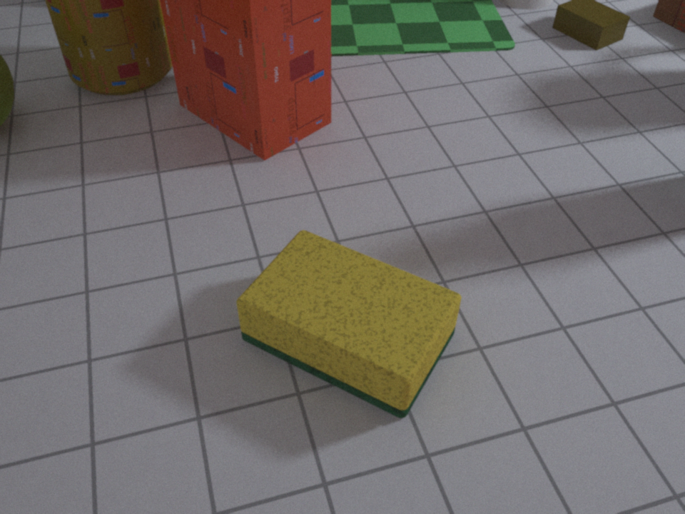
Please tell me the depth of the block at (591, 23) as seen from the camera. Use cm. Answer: Roughly 54.6 centimeters
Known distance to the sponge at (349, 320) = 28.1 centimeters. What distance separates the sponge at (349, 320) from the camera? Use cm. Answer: 28.1 centimeters
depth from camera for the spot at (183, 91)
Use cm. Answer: Roughly 43.2 centimeters
